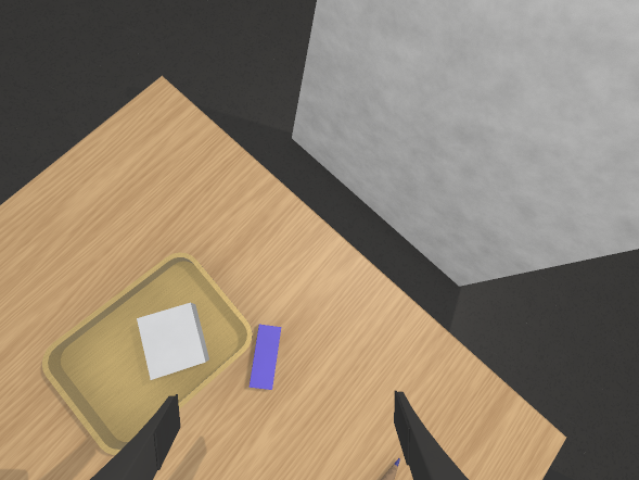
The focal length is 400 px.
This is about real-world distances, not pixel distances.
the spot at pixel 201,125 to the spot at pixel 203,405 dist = 329 mm.
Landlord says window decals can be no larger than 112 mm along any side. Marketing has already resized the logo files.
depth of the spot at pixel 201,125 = 497 mm.
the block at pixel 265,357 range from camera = 436 mm.
